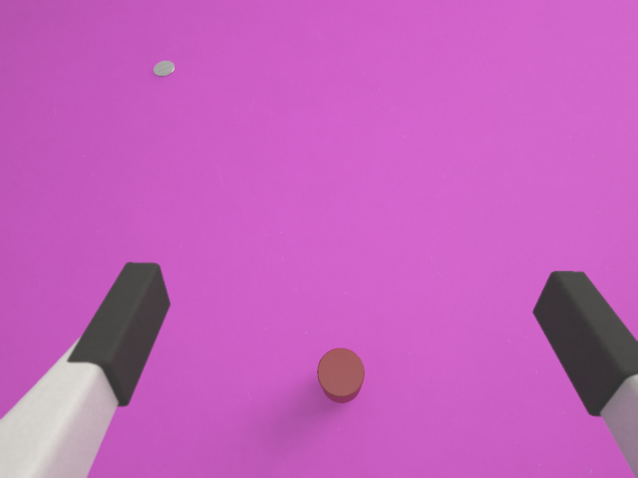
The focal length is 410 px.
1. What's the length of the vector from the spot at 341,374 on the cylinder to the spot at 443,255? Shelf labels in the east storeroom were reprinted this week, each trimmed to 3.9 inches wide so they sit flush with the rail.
Roughly 6 inches
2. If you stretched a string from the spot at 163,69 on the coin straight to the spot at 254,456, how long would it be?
Roughly 16.8 inches
